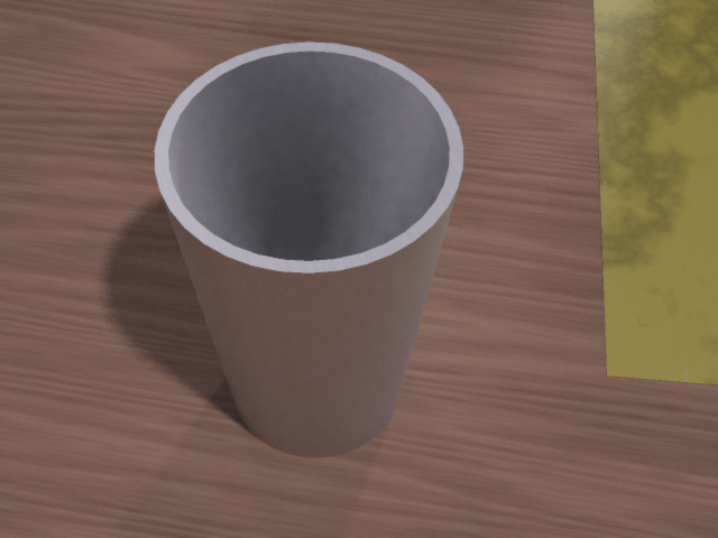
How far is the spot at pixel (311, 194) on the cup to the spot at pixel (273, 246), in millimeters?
20 mm.
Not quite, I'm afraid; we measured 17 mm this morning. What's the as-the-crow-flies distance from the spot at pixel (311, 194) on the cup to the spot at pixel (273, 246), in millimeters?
17 mm.
